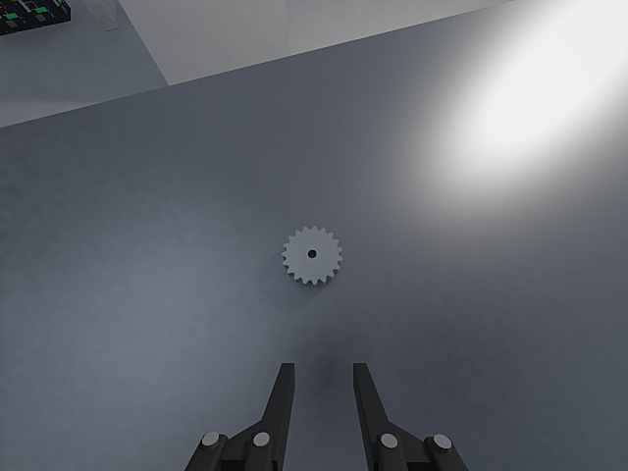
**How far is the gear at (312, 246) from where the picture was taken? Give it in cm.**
23.3 centimeters

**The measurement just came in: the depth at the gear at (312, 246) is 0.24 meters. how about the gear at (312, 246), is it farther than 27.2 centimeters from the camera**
no

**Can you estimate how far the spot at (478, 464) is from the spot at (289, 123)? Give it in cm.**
36.5 centimeters

